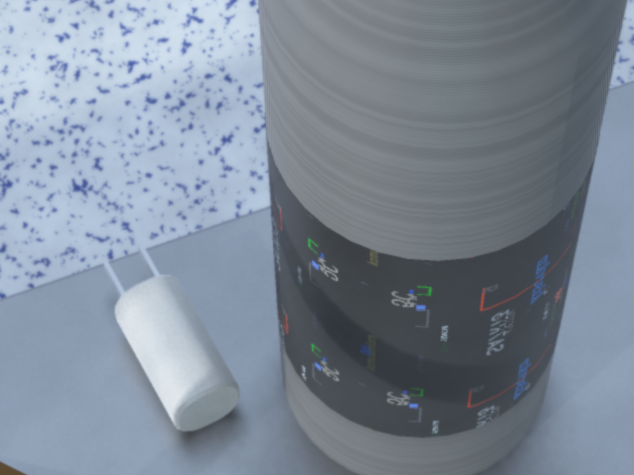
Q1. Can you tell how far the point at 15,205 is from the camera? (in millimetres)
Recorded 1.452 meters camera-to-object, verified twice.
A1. 1452

